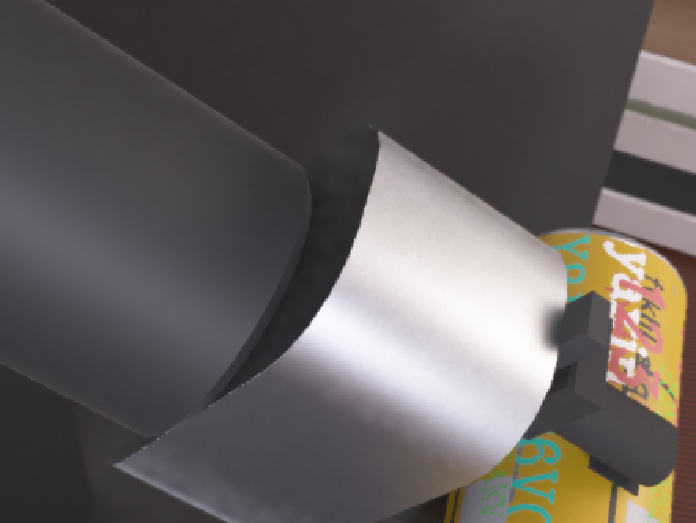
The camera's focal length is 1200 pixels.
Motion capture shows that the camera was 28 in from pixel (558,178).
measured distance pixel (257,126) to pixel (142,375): 13 in
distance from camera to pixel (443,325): 11 in
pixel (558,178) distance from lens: 28 in
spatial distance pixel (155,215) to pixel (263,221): 1 in
